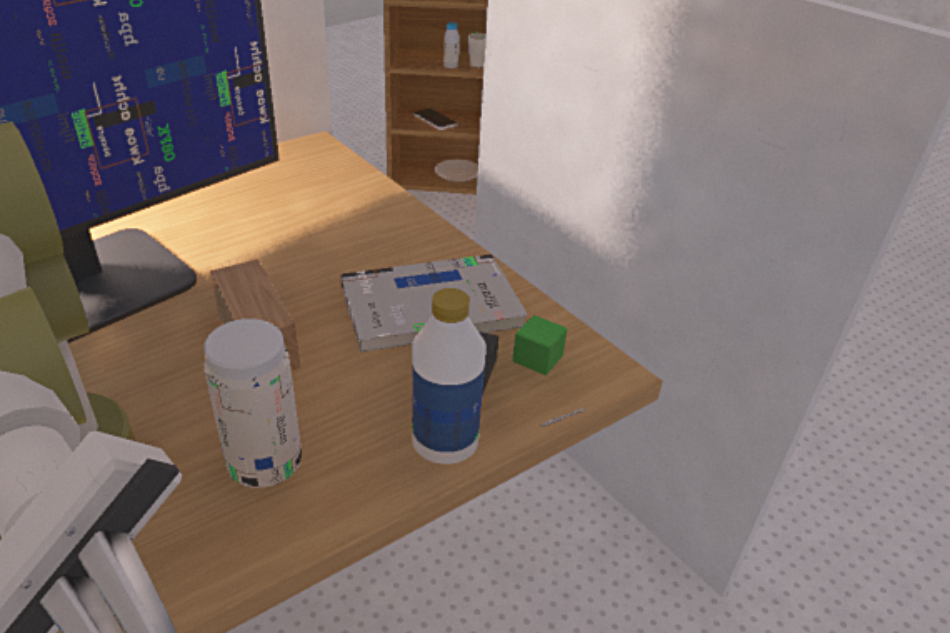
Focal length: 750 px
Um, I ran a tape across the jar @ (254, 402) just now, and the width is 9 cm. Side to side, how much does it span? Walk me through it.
Actual size = 9.0 cm (as stated)
So the width is 9.0 cm.
